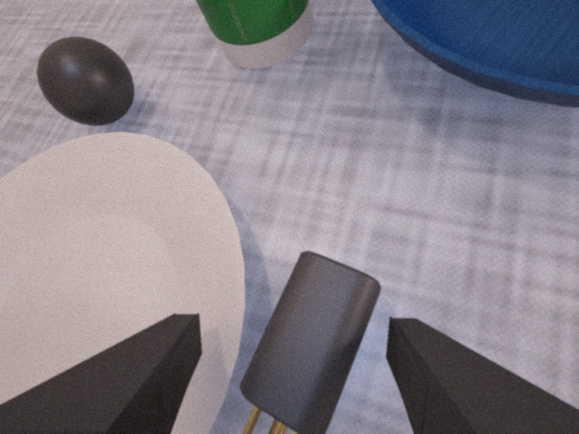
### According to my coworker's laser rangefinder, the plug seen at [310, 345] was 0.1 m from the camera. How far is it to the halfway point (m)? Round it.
Going by the figure you gave, it's 0.05 m.

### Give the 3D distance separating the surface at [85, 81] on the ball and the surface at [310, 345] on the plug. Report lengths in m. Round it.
It comes to 0.17 m.

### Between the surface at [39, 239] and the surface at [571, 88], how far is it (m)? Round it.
I get 0.24 m.

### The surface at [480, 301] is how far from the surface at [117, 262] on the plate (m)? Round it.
I get 0.16 m.

